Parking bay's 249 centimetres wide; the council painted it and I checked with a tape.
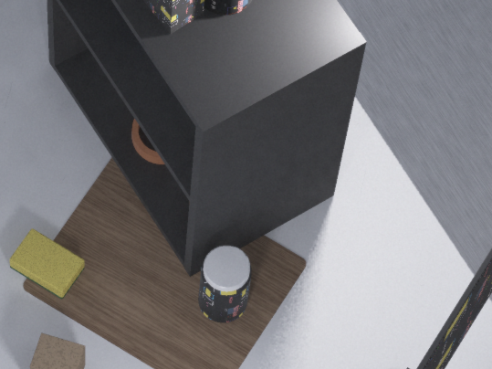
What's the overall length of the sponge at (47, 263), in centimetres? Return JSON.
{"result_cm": 10}

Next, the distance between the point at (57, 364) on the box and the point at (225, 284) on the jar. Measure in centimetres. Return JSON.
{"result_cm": 27}

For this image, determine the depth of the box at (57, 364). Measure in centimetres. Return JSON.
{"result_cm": 389}

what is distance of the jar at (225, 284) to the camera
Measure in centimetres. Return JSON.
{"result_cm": 388}

